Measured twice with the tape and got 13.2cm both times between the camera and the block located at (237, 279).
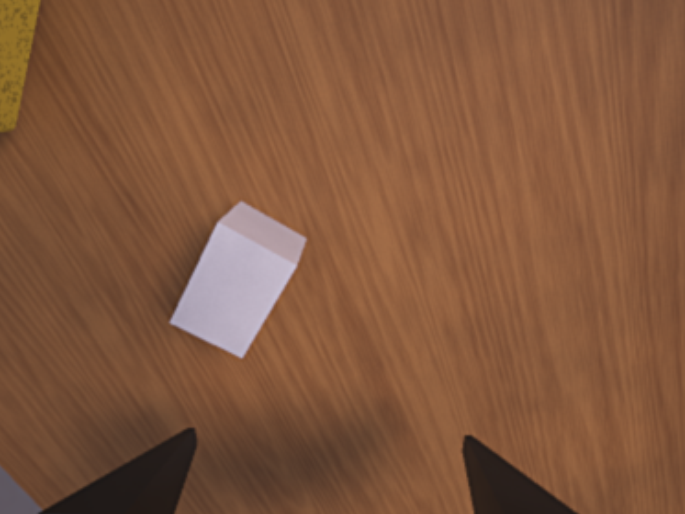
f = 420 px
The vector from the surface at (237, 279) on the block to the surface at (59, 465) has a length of 15.6cm.
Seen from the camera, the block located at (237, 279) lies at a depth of 13.2cm.
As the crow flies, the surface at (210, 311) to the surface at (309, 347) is 4.9cm.
